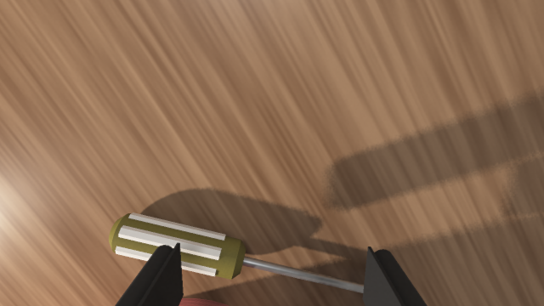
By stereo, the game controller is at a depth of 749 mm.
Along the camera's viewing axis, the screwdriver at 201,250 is 116 mm out.
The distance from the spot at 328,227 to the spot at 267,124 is 54 mm.
